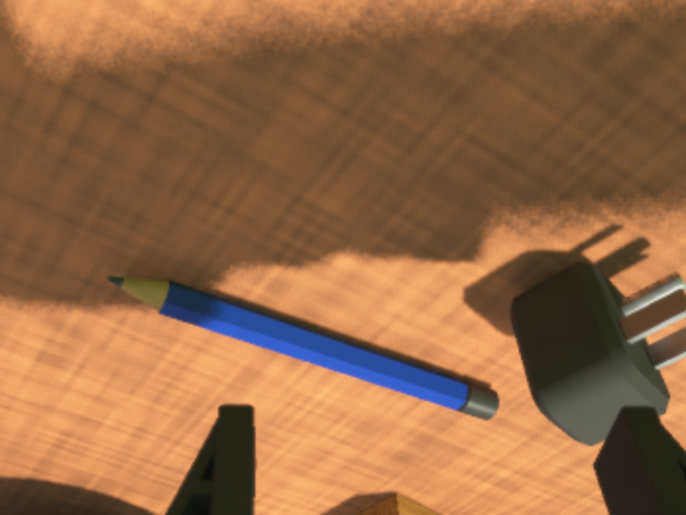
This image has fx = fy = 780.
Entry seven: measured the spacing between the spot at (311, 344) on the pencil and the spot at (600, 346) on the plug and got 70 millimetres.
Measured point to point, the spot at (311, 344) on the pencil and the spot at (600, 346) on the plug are 70 millimetres apart.
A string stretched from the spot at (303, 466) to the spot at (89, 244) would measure 109 millimetres.
